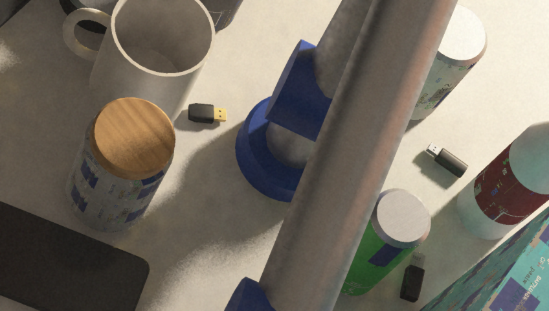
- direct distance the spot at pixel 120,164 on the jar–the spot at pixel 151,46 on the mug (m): 0.219
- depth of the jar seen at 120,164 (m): 1.062
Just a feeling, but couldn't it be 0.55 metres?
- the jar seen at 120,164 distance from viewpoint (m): 1.062
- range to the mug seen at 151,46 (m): 1.252
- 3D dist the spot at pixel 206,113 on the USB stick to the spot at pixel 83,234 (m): 0.166
